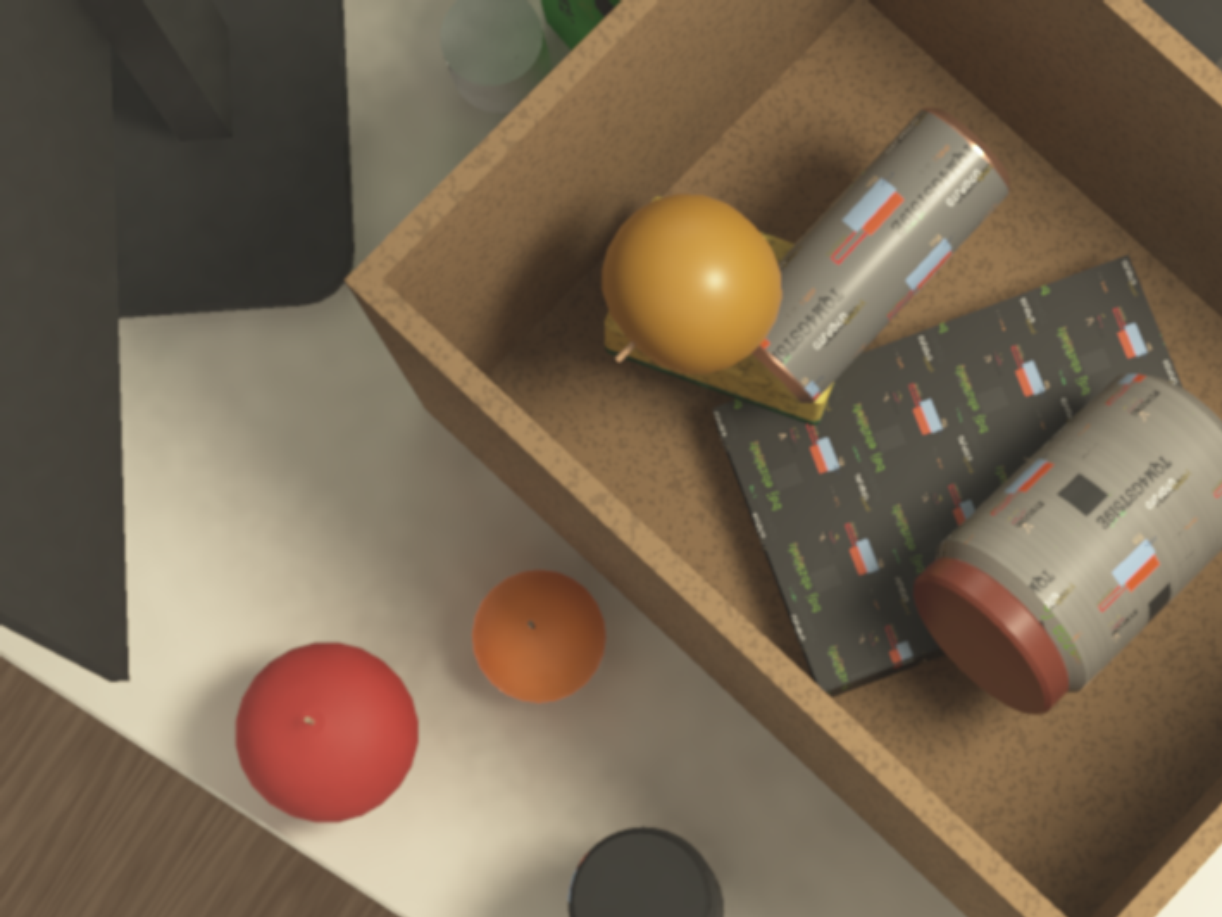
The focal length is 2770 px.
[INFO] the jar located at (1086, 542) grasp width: 8.4 centimetres.
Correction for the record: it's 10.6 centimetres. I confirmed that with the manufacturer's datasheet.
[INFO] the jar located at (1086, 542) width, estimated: 10.6 centimetres.
